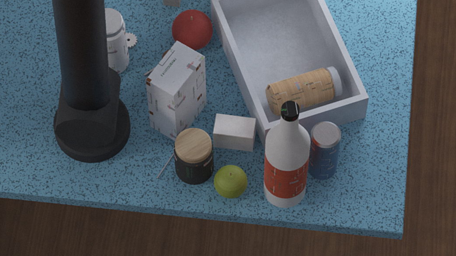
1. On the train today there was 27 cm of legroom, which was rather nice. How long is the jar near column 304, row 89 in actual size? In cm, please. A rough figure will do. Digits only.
14
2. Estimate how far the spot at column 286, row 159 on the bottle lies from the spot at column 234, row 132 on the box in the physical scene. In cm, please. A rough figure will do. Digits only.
20
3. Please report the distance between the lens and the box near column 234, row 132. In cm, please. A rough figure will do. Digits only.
254
